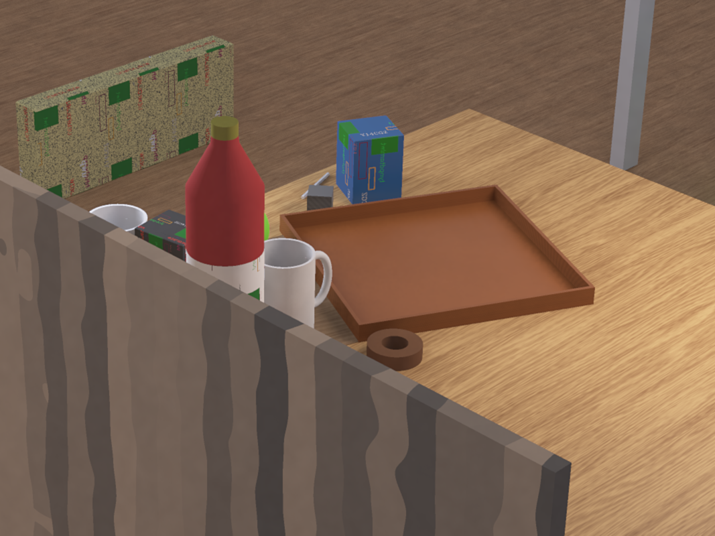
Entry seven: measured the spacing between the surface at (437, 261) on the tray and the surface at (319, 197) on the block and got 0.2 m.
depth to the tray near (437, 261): 2.6 m
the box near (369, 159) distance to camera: 2.7 m
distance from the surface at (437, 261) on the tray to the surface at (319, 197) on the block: 0.2 m
